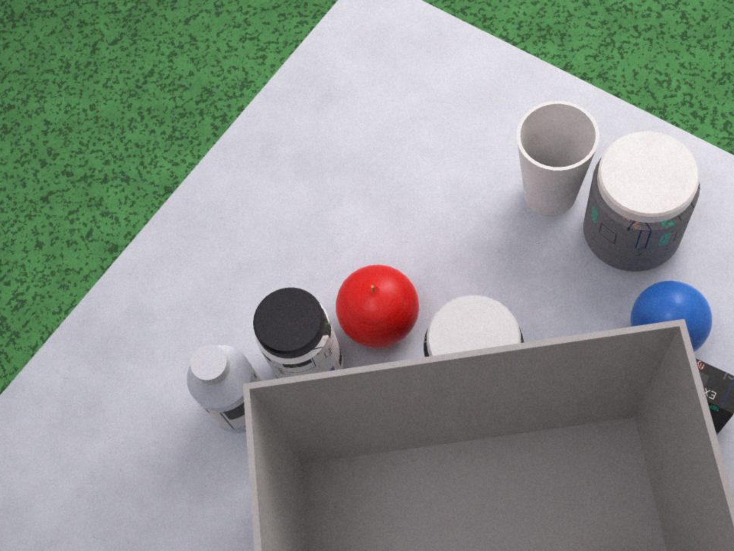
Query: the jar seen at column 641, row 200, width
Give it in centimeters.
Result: approx. 8.5 cm
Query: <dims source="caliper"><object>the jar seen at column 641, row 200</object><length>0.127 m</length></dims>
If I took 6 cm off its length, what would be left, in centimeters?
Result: 6.7 cm
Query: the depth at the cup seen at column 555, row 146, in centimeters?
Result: approx. 93.3 cm
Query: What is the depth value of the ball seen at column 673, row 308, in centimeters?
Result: approx. 83.1 cm
